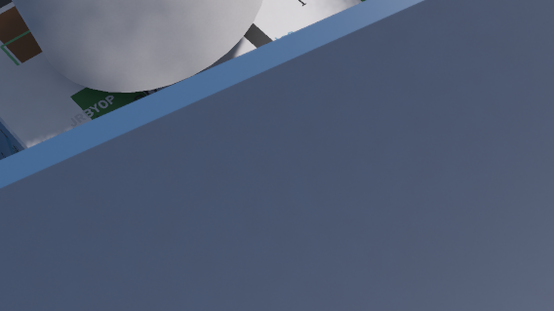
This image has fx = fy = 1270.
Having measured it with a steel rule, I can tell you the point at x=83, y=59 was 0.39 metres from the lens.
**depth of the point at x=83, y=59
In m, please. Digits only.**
0.39

